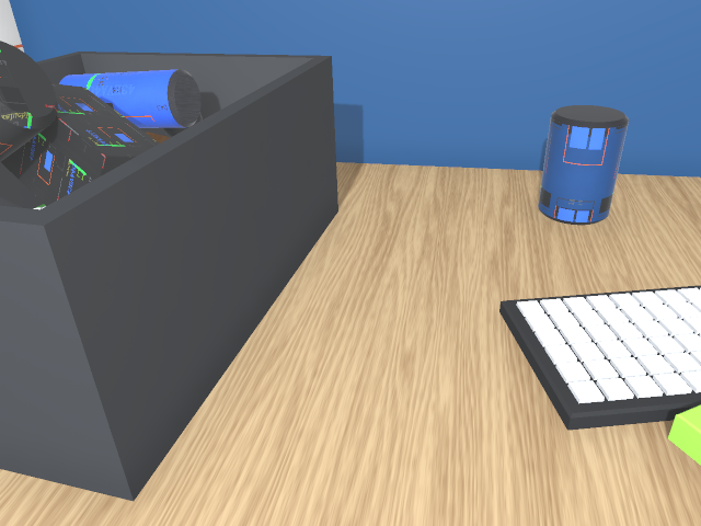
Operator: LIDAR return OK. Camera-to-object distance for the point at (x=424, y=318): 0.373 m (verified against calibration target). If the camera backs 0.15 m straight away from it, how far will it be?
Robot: 0.523 m
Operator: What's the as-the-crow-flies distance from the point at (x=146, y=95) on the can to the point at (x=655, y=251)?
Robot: 0.408 m
